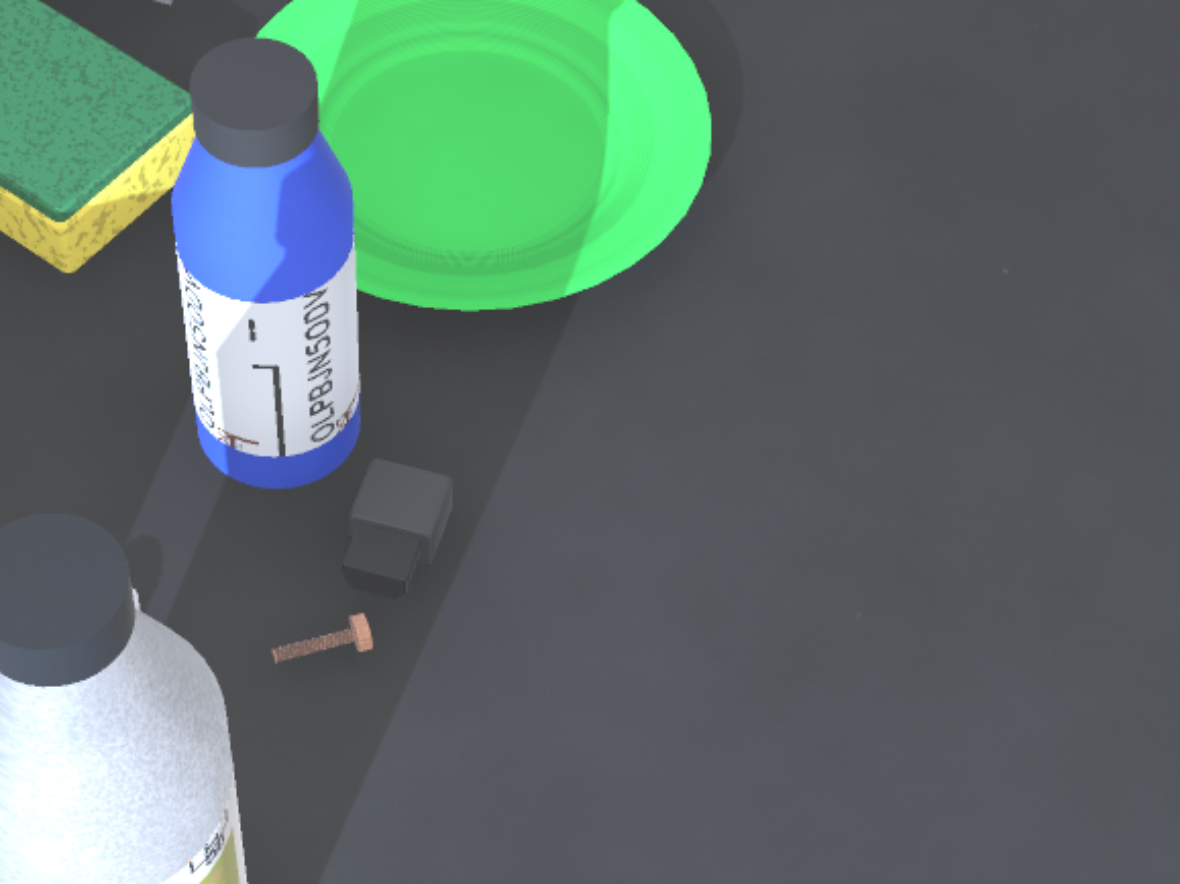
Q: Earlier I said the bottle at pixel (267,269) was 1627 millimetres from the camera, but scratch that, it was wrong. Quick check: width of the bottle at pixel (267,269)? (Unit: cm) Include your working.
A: Distance from the camera ~ 66.7 cm
Edges: (180, 268), (353, 257)
Span in pixels = sqrt((353 - 180)**2 + (268 - 257)**2) = 173 px
Focal length ~ 2680 px
Physical span = distance from the camera * span in pixels / focal length = 66.7 * 173 / 2680 = 4.3 cm
